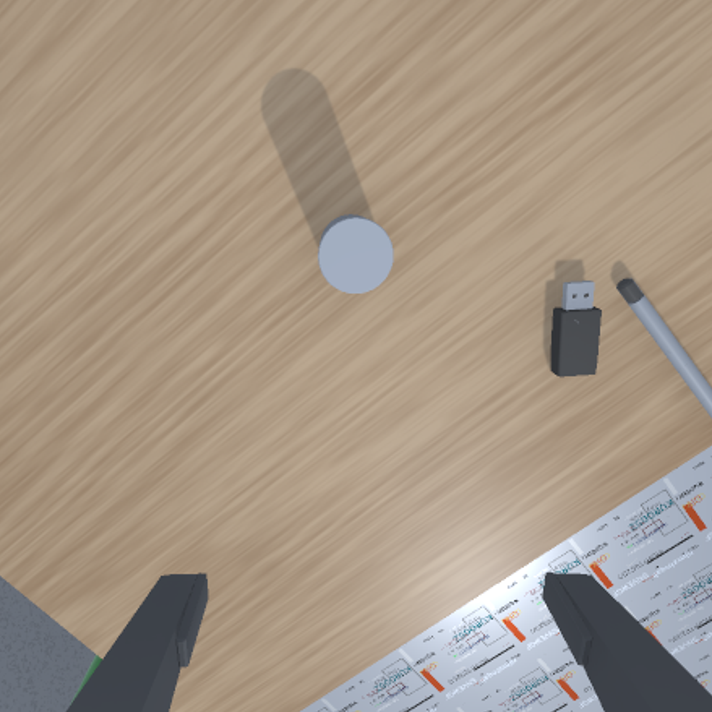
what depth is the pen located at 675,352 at 23.6 cm
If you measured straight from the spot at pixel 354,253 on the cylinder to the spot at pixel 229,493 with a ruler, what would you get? 14.6 cm
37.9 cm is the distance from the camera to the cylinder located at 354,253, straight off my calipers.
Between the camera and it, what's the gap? 37.9 cm
